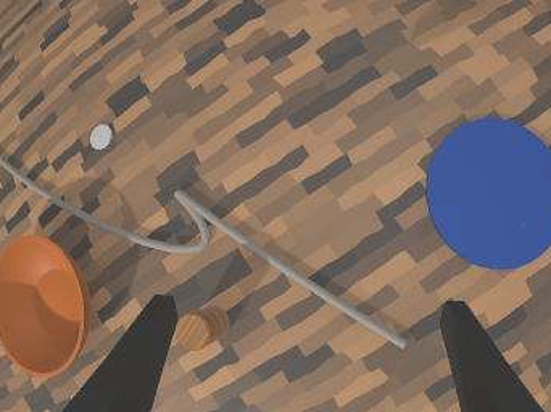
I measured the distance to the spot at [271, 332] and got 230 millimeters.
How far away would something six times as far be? 1380 millimeters
